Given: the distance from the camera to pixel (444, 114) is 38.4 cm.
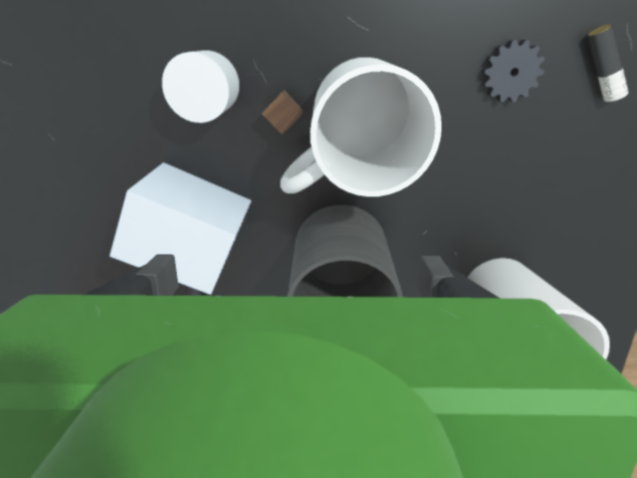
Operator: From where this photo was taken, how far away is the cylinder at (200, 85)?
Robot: 33.2 cm
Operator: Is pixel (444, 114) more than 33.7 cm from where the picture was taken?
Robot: yes
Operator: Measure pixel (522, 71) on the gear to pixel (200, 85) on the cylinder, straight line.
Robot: 28.1 cm
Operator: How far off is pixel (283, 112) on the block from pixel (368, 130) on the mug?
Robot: 8.5 cm
